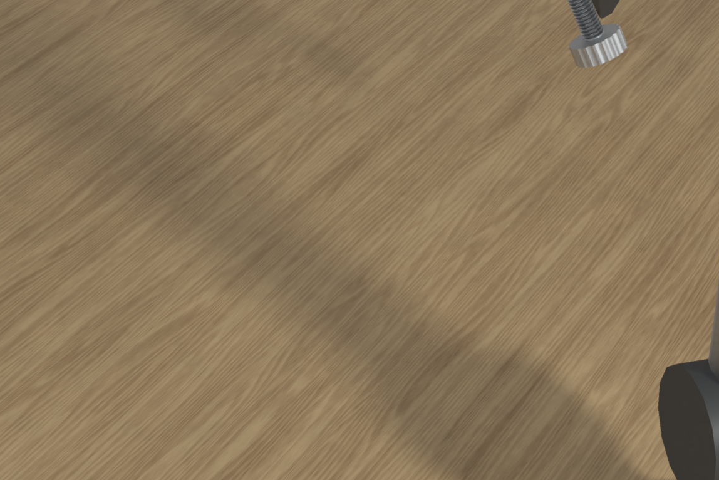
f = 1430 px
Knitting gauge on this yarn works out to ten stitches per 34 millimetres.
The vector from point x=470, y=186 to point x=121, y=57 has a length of 453 millimetres.
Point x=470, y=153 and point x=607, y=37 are 291 millimetres apart.
